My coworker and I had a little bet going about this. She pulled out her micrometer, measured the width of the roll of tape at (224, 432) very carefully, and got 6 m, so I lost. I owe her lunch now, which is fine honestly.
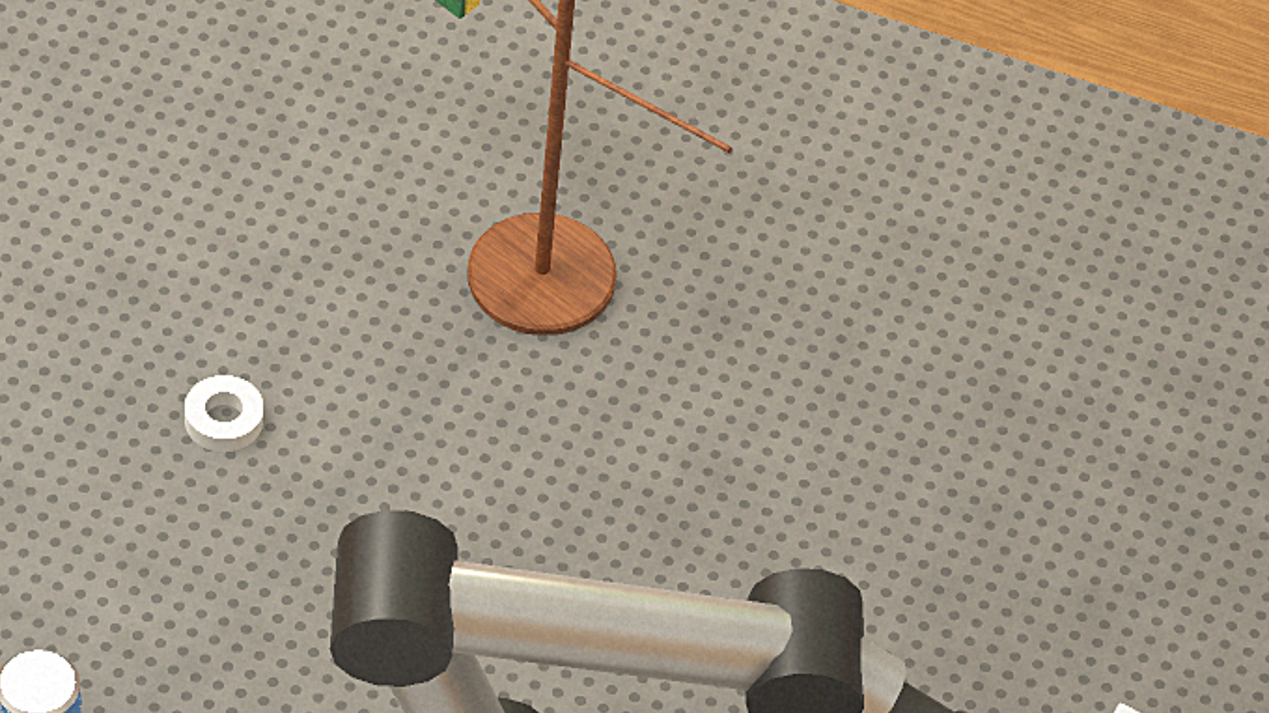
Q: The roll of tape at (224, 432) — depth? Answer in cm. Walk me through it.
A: 6 m can't be right, so I'll go by the picture.
Physical size ≈ 6.4 cm
Edge pixels: (185, 413), (262, 413)
Size in the image = 262 - 185 = 77 px
Focal length ≈ 5230 px
Depth = focal length · physical size / size in the image = 5230 · 6.4 / 77 = 434.7 cm
